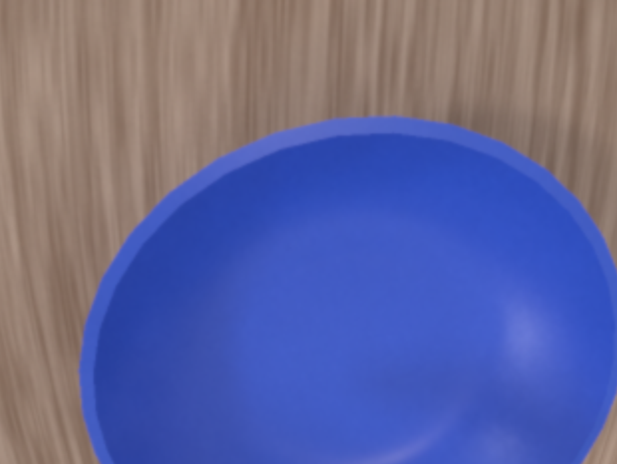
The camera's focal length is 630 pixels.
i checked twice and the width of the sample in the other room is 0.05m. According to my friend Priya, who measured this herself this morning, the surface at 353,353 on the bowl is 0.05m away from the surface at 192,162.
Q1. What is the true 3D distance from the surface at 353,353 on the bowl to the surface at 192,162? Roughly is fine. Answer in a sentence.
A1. A string stretched from the surface at 353,353 on the bowl to the surface at 192,162 would measure 0.05m.

